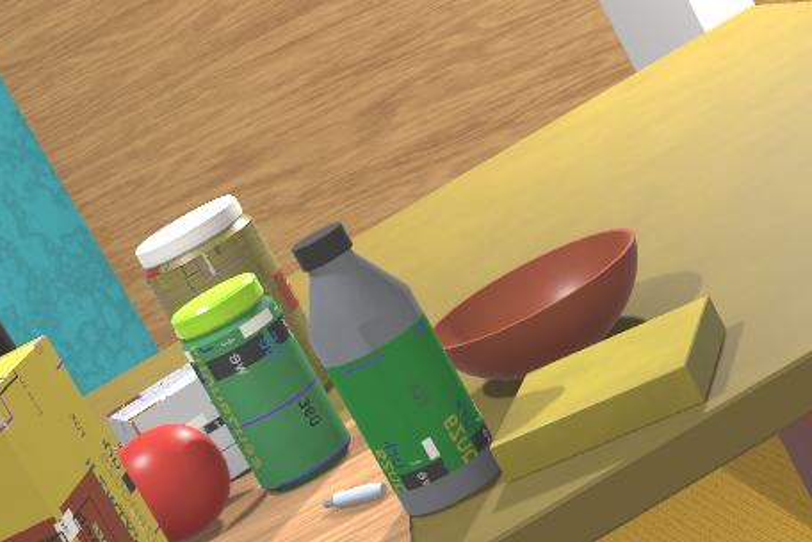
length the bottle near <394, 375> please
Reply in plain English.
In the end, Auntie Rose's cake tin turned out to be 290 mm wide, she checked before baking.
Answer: 158 mm or so.
